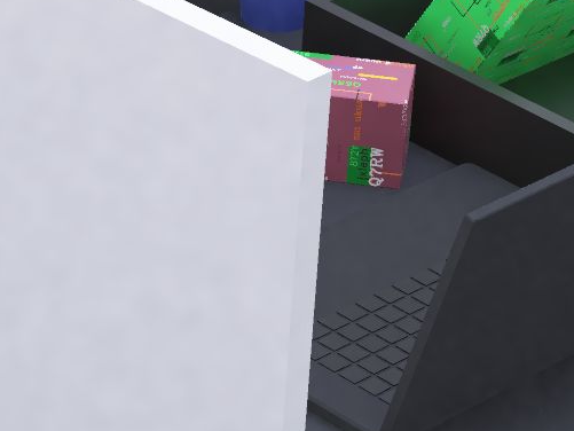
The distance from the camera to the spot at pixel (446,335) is 2.1 m.
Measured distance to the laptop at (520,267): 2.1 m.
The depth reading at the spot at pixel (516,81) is 2.6 m.
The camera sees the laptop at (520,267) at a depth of 2.1 m.
